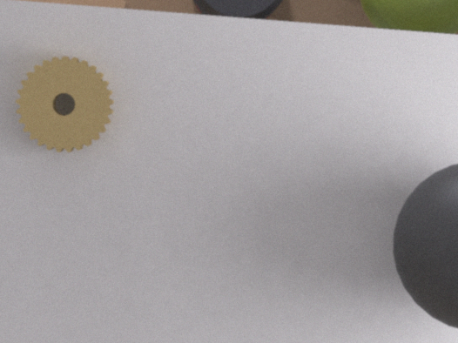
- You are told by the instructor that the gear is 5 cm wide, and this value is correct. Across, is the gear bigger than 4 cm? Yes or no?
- Yes
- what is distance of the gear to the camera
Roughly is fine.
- About 92 cm
